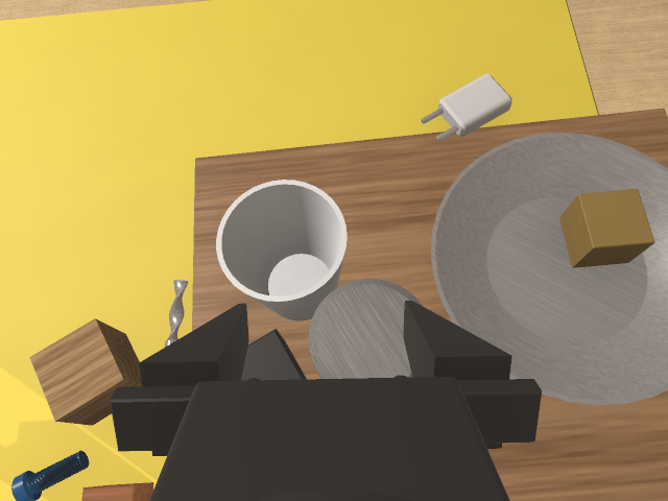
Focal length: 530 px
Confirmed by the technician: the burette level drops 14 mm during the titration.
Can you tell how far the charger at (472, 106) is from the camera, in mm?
397 mm
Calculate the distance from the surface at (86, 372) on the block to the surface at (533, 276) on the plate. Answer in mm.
293 mm
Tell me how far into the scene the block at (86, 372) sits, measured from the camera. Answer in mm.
317 mm
